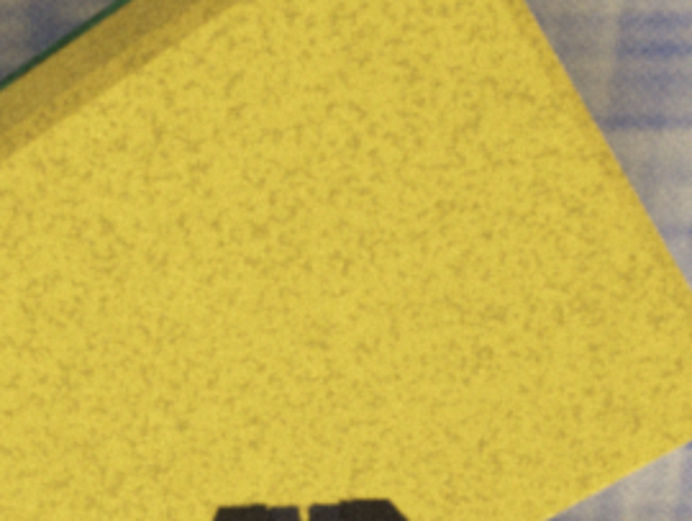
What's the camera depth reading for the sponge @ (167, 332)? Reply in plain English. 152 mm or so.
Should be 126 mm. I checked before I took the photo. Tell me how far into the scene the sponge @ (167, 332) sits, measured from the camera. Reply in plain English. It's 126 mm away.
